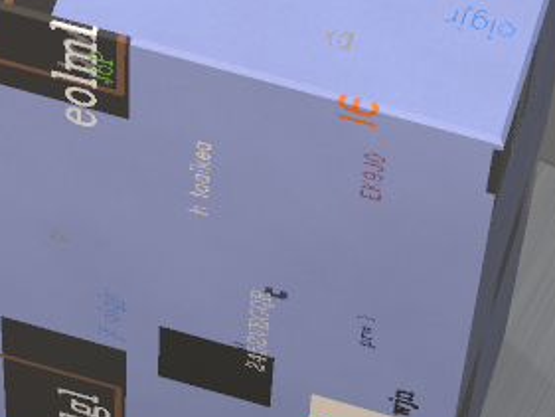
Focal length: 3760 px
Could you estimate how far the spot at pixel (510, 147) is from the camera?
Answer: 54.1 centimeters
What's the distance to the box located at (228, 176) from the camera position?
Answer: 55.3 centimeters
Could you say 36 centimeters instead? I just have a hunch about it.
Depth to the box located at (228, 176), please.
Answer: 55.3 centimeters
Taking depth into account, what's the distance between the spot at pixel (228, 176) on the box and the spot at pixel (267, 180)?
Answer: 0.6 centimeters
